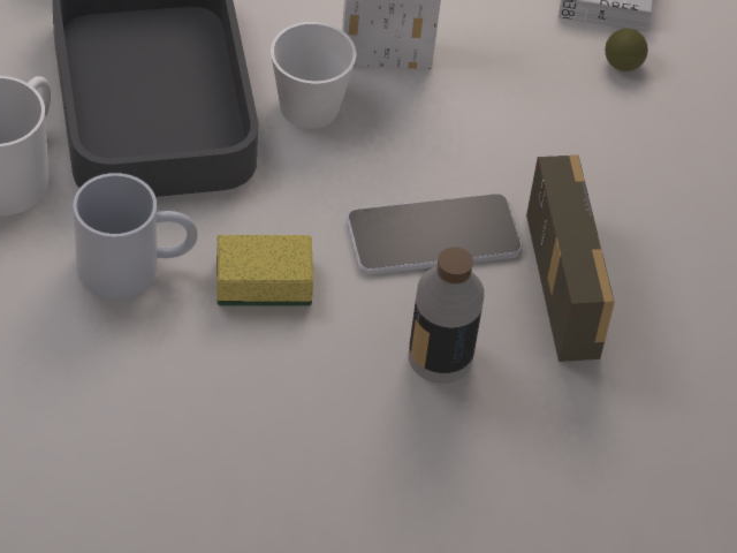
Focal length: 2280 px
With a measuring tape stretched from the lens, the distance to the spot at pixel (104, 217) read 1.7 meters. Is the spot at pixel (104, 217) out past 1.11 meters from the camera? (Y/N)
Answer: Y.
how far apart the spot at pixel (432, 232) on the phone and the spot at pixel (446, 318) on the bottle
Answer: ~0.15 meters.
